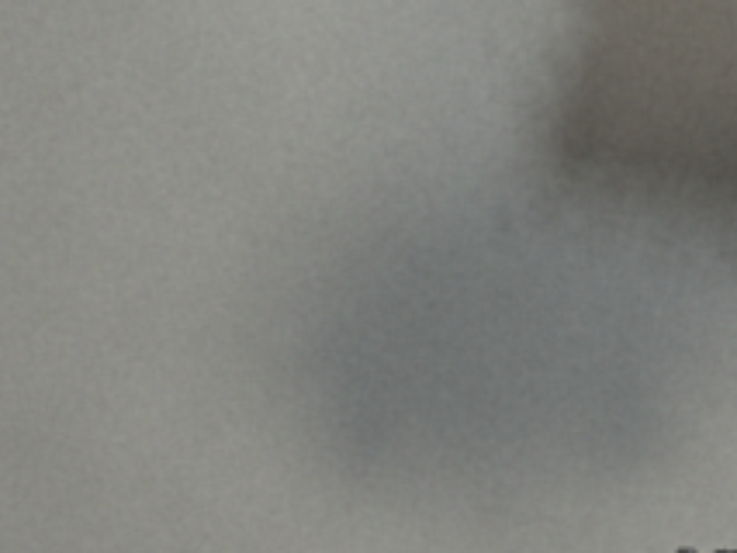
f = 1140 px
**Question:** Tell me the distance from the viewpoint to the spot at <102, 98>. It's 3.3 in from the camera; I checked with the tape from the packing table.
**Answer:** 3.3 in

